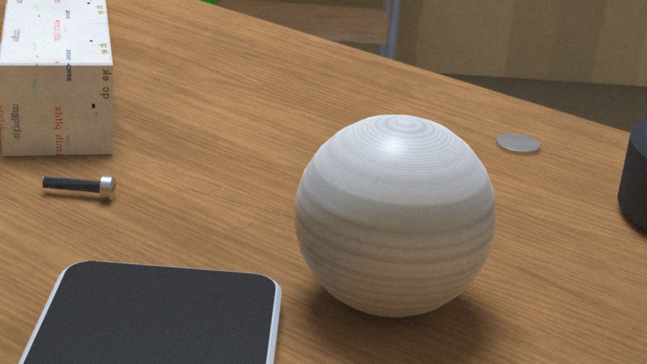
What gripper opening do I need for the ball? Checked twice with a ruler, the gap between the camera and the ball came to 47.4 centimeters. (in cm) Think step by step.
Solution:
Distance from the camera = 47.4 cm, as given
Opposite edges: (296, 235), (494, 195)
Size in the image = sqrt((494 - 296)**2 + (235 - 195)**2) = 202 px
Focal length ~ 1150 px
Real size = distance from the camera * size in the image / focal length = 47.4 * 202 / 1150 = 8.3 cm
